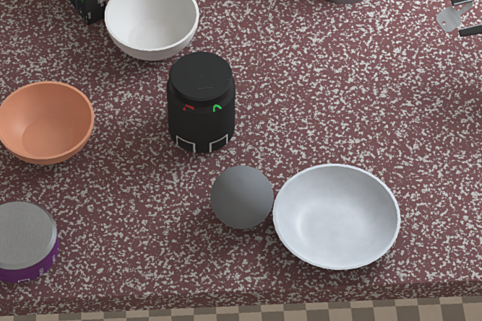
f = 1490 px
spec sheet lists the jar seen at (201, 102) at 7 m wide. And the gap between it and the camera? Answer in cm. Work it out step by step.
7 m can't be right, so I'll go by the picture.
Real size ~ 7.3 cm
Edges: (167, 102), (235, 102)
Apparent size = 235 - 167 = 68 px
Depth = focal length * real size / apparent size = 1490 * 7.3 / 68 = 160.0 cm
